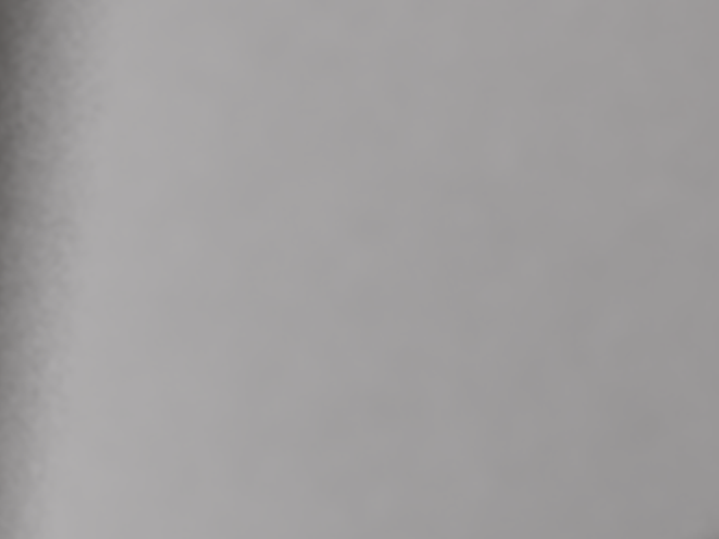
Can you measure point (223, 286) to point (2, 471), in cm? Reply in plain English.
roughly 3.9 cm
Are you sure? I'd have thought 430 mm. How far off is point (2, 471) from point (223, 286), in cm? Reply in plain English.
It's about 3.9 cm.
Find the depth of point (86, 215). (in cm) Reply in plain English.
It's about 13.6 cm away.
